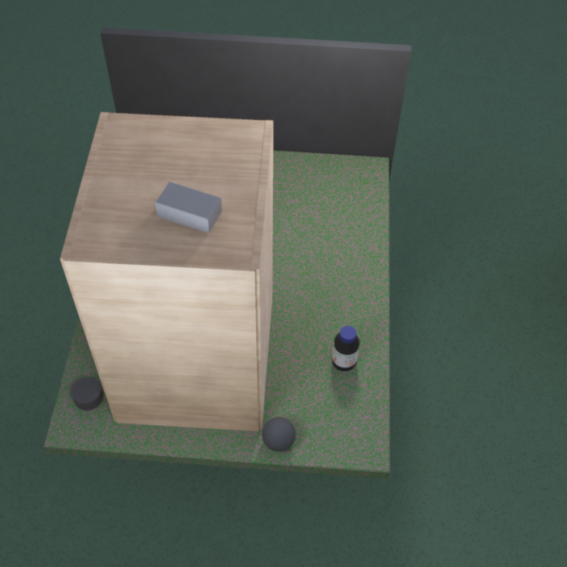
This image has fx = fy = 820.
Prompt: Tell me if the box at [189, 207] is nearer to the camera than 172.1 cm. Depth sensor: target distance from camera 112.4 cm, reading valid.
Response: yes

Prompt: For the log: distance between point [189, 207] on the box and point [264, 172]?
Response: Straight line: 14.3 cm.

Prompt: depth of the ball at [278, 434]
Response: It's 141.9 cm away.

